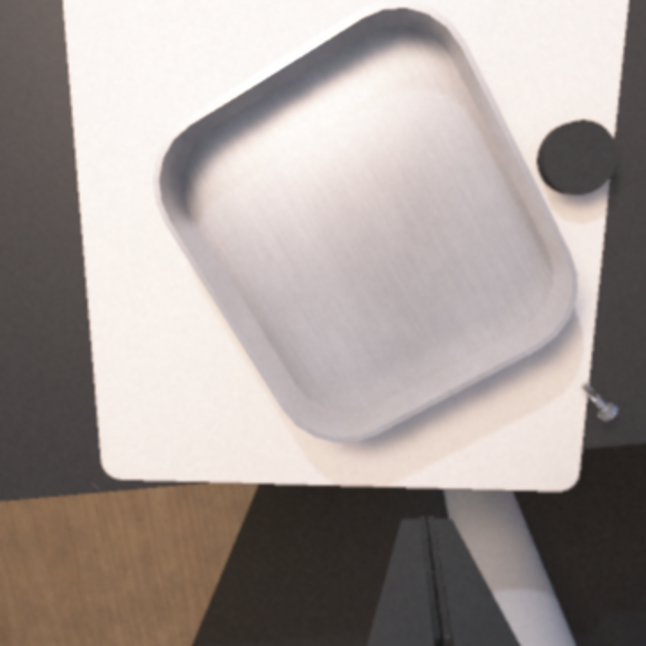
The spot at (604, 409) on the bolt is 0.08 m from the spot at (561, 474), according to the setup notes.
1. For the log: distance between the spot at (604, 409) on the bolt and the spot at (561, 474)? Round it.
0.08 m.
